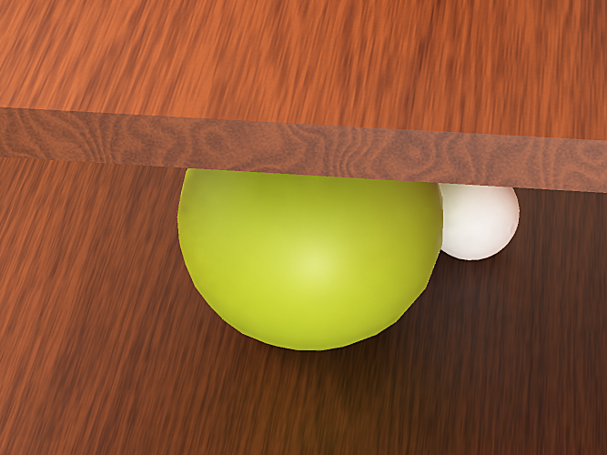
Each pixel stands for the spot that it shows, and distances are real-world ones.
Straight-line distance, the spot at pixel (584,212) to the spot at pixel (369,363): 9.8 centimeters.
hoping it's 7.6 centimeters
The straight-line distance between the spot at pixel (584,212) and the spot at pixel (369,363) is 9.8 centimeters.
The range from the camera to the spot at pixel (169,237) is 57.9 centimeters.
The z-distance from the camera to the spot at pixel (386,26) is 40.1 centimeters.
